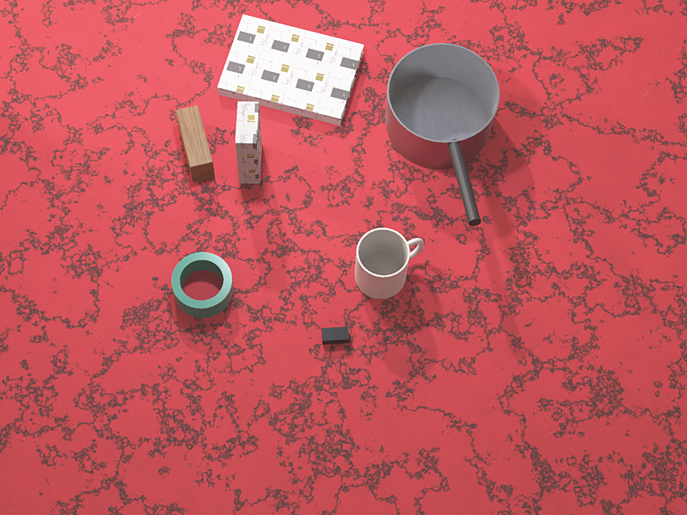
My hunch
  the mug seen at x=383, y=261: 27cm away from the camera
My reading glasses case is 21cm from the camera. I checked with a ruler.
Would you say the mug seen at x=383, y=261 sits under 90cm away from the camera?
no

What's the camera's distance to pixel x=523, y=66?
272cm

